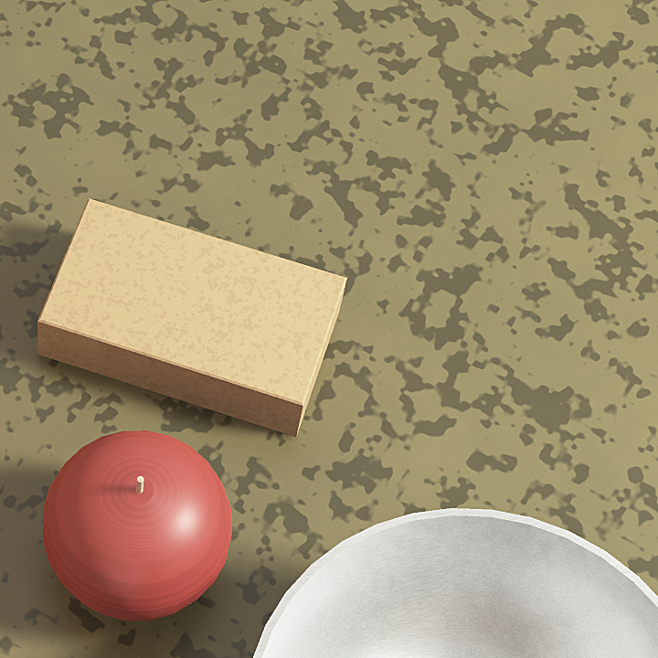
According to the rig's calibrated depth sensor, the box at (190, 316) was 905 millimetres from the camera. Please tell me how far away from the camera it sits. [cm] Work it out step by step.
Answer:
Distance = 90.5 cm (from the question)
No estimate is needed, so the answer is 90.5 cm.
